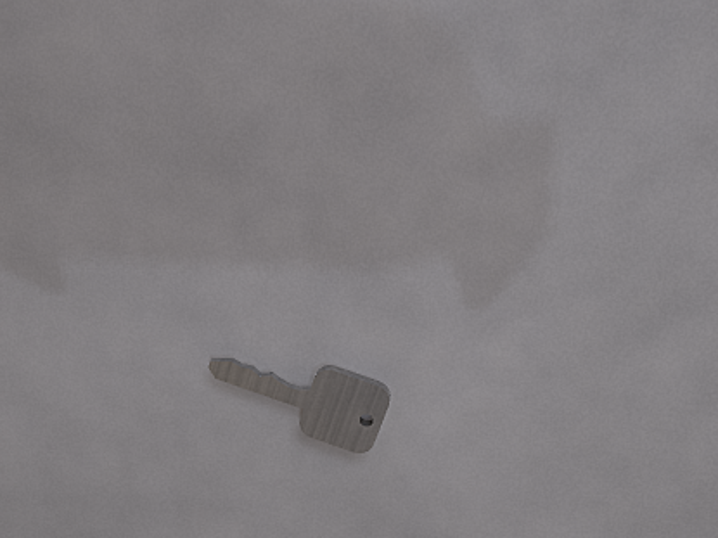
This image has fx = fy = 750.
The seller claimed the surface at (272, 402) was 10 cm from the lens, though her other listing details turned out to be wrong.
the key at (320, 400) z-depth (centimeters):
22
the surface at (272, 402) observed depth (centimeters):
22
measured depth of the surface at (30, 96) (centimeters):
20
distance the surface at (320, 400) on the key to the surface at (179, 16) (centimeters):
11
